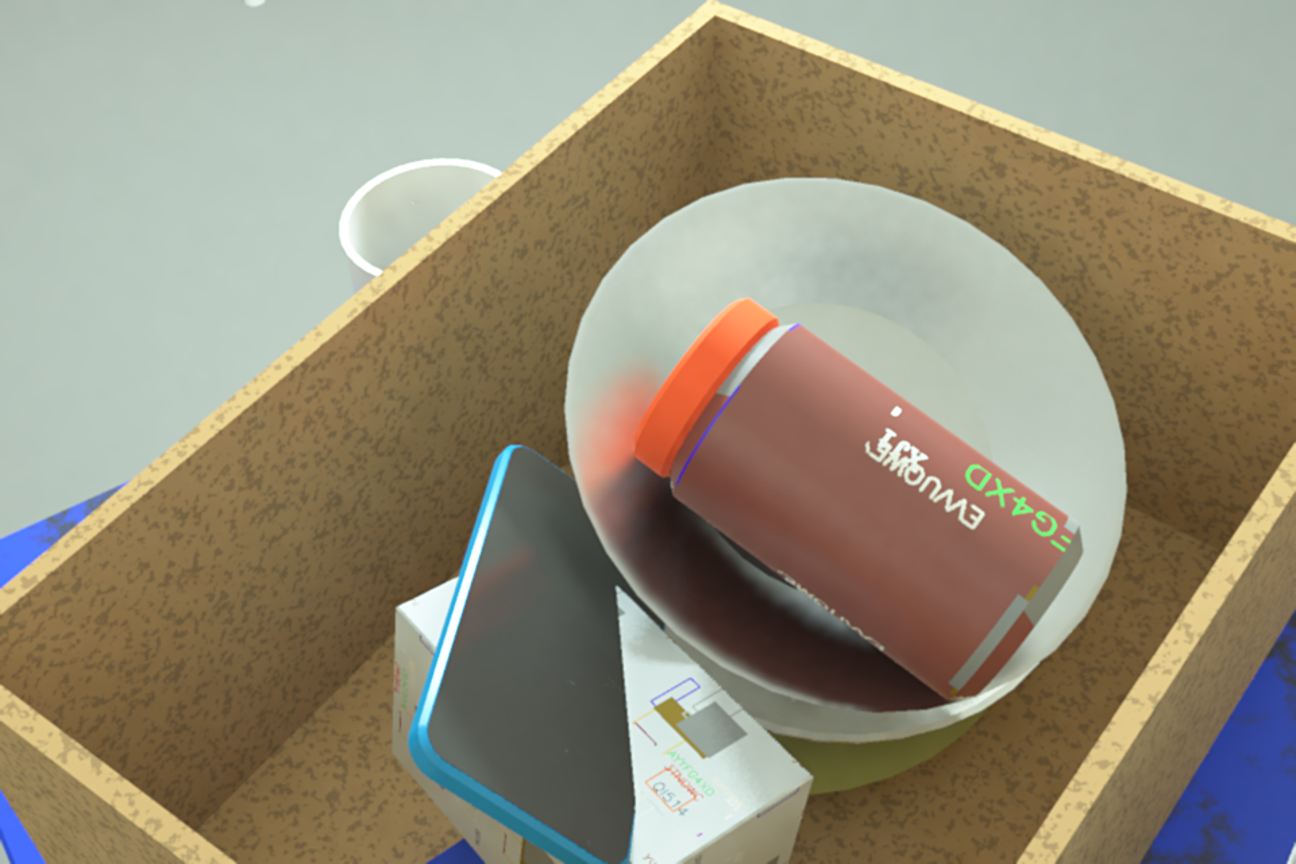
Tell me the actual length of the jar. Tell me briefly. The longest visible dimension of the jar is 5.3 inches.
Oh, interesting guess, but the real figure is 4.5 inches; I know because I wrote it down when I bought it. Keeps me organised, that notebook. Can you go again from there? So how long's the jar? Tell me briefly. The longest visible dimension of the jar is 4.5 inches.
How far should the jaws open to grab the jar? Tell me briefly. Width-wise, the jar comes in at 2.3 inches.
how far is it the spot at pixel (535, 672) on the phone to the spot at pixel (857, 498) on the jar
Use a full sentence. The direct distance between the spot at pixel (535, 672) on the phone and the spot at pixel (857, 498) on the jar works out to 3.7 inches.
